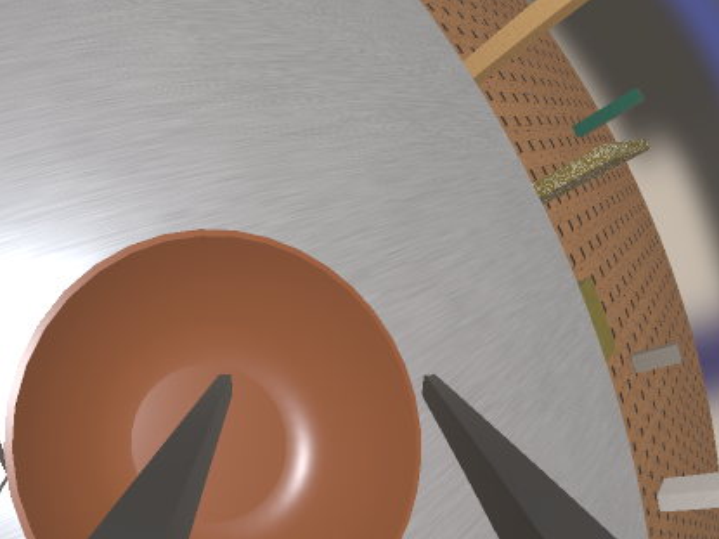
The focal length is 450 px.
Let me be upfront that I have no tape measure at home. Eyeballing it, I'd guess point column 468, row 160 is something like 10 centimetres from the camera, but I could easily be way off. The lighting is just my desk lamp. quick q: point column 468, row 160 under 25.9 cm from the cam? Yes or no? no
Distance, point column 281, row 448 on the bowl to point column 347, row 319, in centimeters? 6.9 cm
